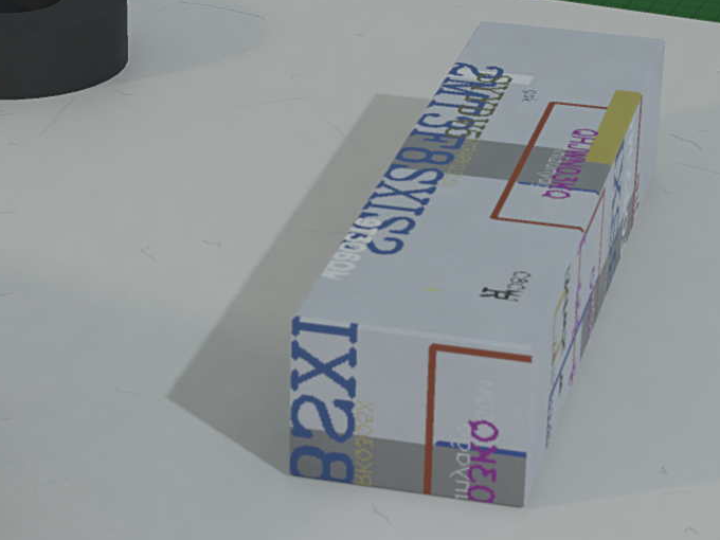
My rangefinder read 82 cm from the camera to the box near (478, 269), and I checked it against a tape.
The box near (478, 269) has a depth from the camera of 82 cm.
